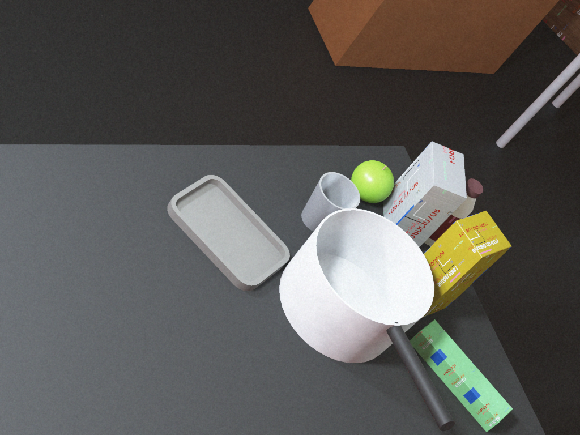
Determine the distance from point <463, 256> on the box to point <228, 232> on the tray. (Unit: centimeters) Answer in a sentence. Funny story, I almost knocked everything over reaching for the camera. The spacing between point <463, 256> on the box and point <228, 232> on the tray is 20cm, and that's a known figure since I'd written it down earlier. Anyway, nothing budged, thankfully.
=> The direct distance between point <463, 256> on the box and point <228, 232> on the tray works out to 20 centimeters.
